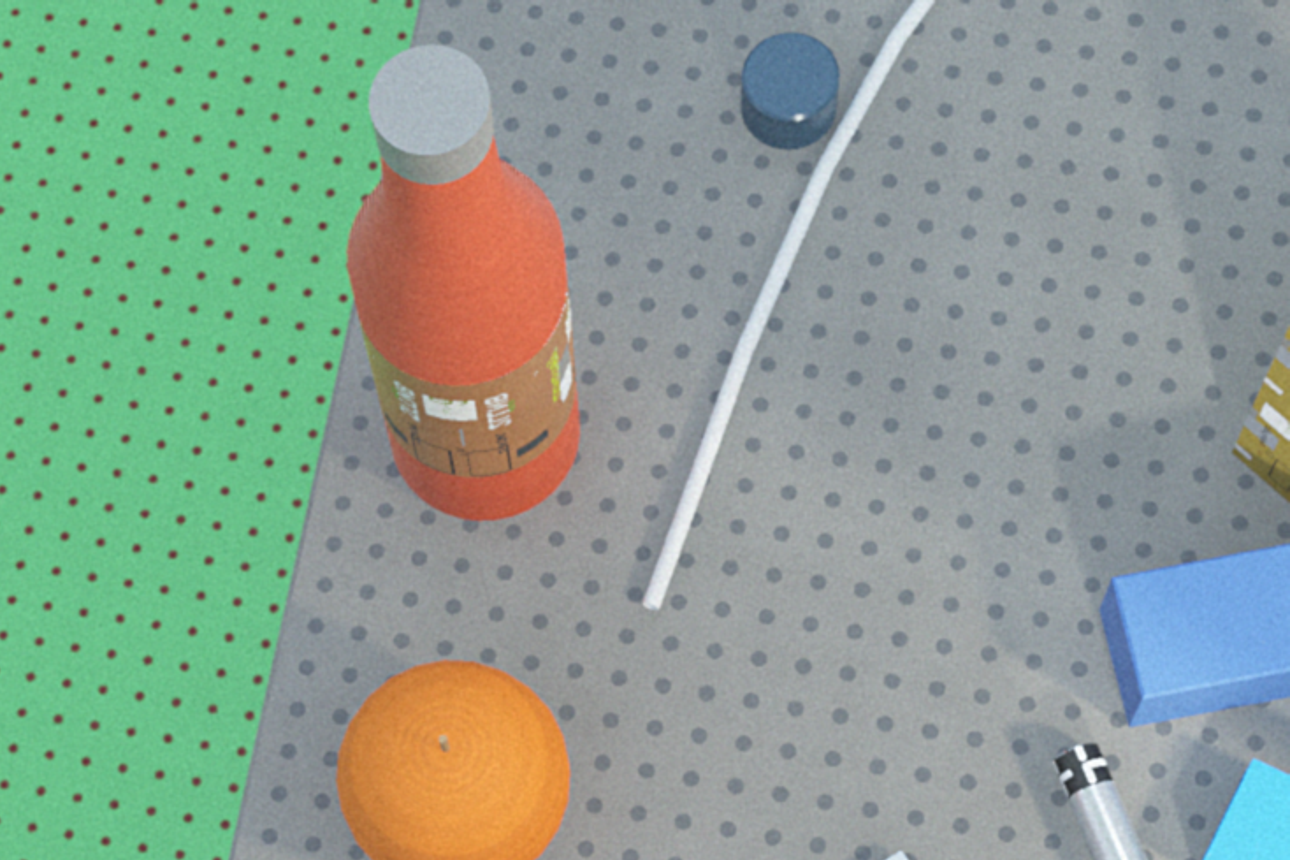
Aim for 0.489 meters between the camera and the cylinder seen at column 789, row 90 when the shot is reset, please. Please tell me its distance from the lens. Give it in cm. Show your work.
Physical size ≈ 3.0 cm
Opposite edges: (743, 88), (838, 93)
Size in pixels = √((838 - 743)² + (93 - 88)²) = 95 px
Focal length ≈ 3260 px
Depth = focal length · physical size / size in pixels = 3260 · 3.0 / 95 = 102.9 cm
